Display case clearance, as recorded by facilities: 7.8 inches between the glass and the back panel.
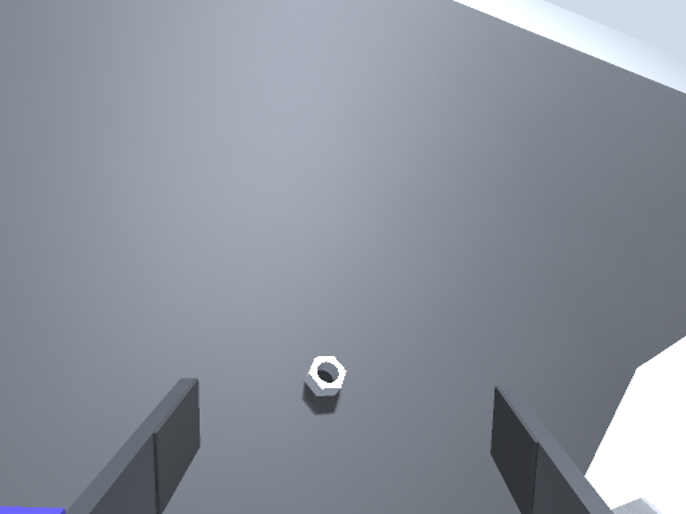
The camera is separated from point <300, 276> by 8.8 inches.
